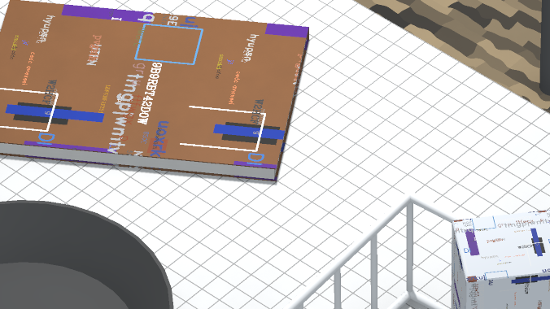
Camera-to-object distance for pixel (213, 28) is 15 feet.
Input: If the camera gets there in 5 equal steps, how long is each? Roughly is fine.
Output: 3 feet.
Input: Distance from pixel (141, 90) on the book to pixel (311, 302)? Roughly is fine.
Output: 1 foot.
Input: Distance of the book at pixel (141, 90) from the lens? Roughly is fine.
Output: 15 feet.
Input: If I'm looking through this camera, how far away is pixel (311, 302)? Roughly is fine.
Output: 14 feet.
